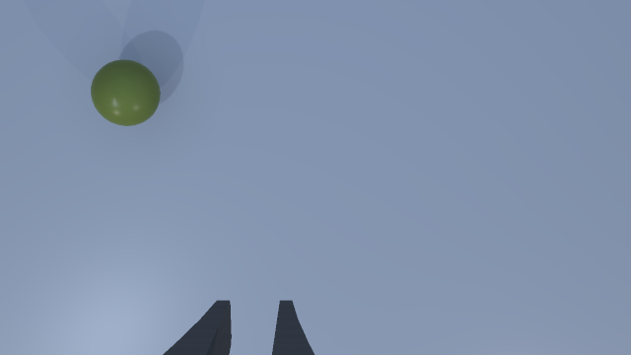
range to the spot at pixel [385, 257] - 0.374 m.
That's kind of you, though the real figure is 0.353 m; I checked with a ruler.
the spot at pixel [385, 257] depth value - 0.353 m.
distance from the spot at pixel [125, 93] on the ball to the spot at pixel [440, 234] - 0.207 m.
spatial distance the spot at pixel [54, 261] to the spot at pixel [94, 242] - 0.03 m.
